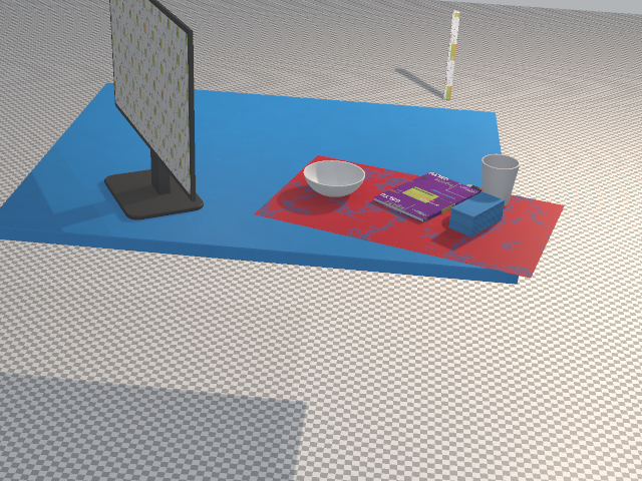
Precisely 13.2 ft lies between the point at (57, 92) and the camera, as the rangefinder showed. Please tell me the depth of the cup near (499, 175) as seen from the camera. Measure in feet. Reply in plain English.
That's 6.2 ft.

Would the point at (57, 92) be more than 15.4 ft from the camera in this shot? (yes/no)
no

